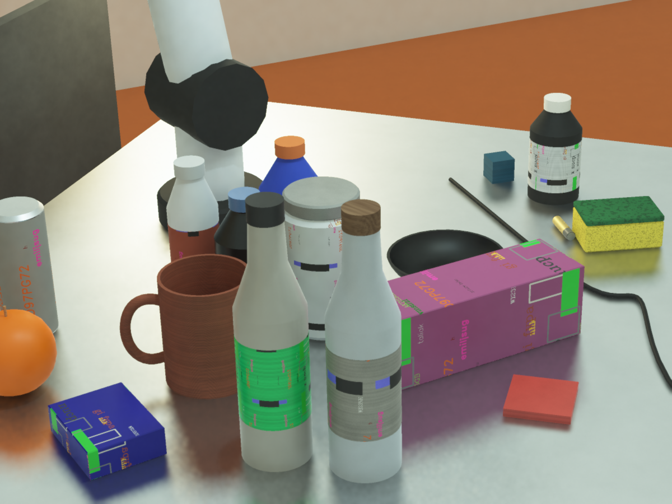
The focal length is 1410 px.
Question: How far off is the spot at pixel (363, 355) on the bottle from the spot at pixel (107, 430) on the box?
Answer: About 236 mm

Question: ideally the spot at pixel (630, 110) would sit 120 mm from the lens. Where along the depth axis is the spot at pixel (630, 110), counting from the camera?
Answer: About 4310 mm

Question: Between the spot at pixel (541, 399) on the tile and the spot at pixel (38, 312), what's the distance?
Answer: About 481 mm

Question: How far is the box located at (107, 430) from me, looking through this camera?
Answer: About 1171 mm

